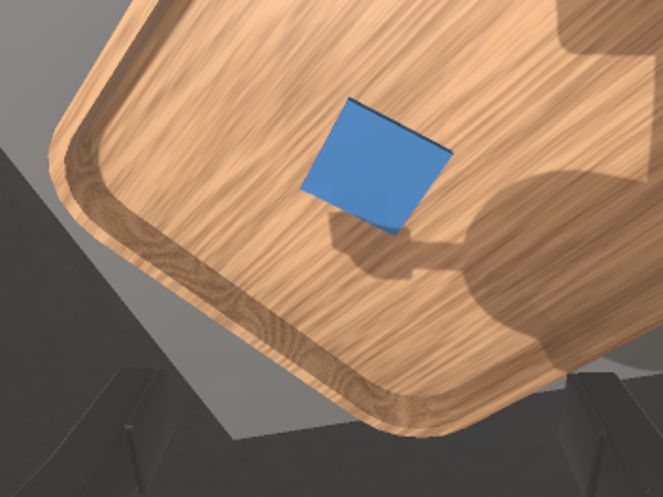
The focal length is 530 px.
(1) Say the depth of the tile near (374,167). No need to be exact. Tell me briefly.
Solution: It's roughly 23cm from the lens.
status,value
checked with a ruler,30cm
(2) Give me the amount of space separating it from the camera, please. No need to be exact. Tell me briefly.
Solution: The stated value is 30cm.
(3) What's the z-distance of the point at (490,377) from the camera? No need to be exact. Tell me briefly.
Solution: The depth is 38cm.
